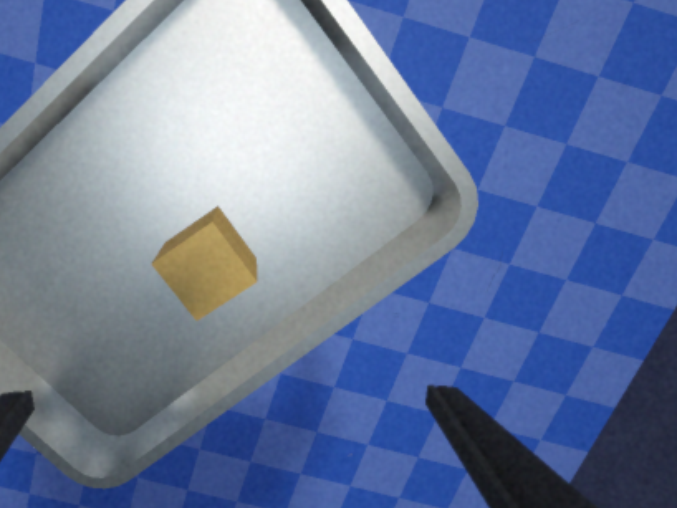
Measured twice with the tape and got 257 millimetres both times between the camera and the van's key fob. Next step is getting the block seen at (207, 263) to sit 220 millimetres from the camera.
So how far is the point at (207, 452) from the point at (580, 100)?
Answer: Around 250 millimetres.
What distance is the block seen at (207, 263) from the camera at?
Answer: Around 183 millimetres.
